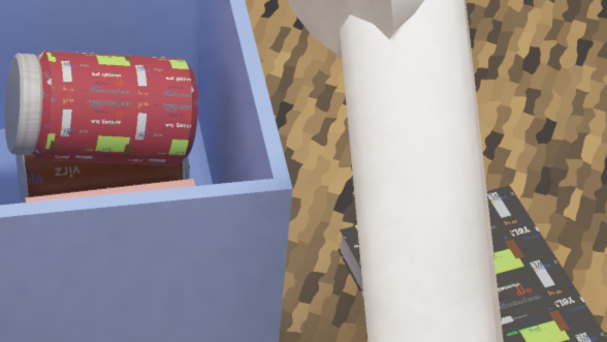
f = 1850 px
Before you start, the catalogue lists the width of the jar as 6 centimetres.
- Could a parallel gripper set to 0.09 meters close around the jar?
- yes
